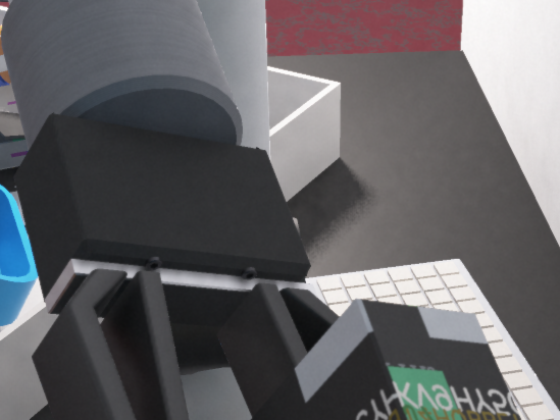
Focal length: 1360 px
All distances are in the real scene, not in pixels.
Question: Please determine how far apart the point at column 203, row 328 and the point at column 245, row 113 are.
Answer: They're about 106 millimeters apart.

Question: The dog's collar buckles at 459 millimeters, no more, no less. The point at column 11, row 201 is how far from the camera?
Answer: Looks like 1089 millimeters.

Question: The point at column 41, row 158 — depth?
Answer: Roughly 423 millimeters.

